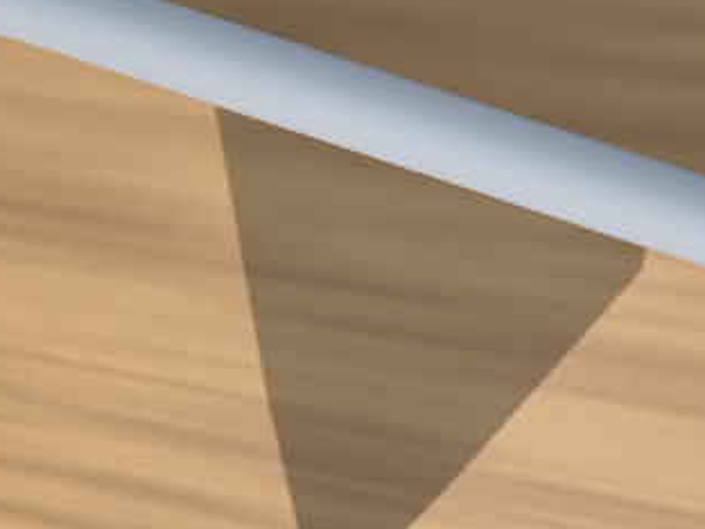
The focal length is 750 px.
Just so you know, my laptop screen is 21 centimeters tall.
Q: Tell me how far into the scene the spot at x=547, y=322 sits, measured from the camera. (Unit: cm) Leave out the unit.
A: 7.6
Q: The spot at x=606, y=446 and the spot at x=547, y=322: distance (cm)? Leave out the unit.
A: 1.9
